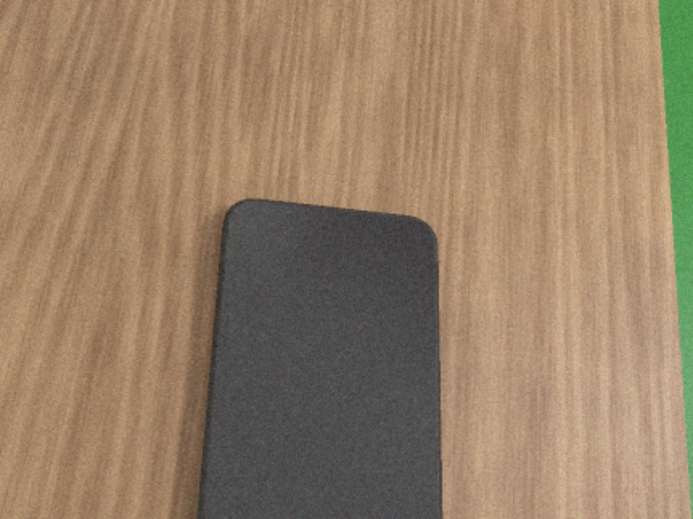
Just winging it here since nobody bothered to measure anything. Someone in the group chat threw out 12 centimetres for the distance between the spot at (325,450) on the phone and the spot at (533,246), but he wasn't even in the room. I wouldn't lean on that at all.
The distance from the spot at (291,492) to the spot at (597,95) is 20.1 centimetres.
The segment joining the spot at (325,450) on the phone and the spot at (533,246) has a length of 11 centimetres.
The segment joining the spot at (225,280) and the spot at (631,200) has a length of 16.1 centimetres.
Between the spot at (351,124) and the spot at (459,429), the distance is 11.7 centimetres.
